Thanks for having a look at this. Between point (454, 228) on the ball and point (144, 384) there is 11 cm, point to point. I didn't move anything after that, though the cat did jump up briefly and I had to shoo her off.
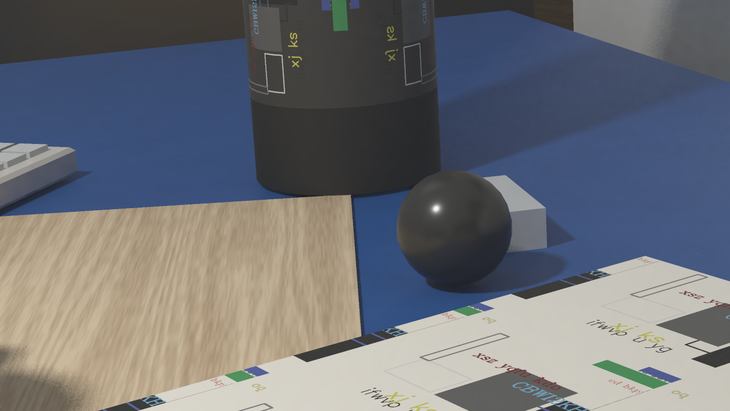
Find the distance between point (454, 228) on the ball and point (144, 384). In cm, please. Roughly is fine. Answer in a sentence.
Going straight from point (454, 228) on the ball to point (144, 384) covers 11 cm.

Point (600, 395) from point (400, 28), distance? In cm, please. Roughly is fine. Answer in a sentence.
The straight-line distance between point (600, 395) and point (400, 28) is 29 cm.

